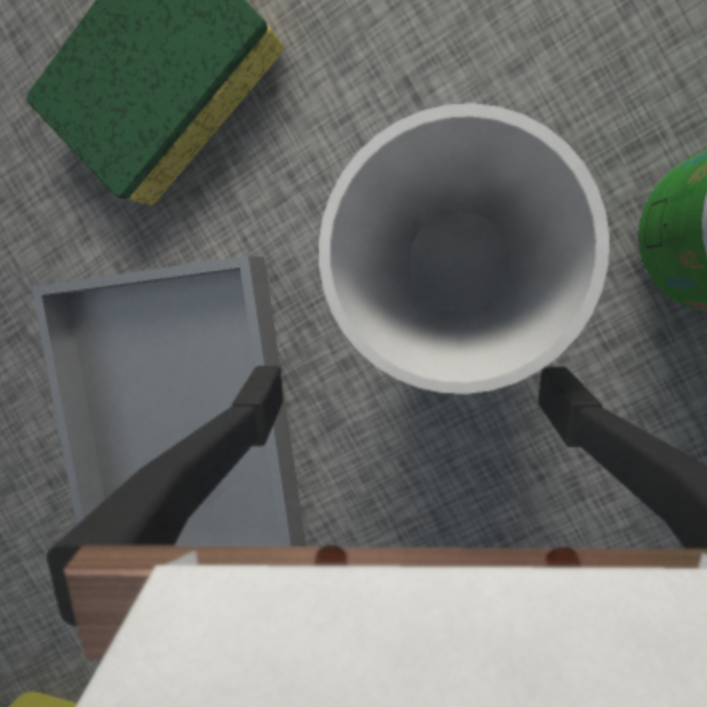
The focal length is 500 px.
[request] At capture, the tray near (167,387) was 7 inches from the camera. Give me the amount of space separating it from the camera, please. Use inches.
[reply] 7
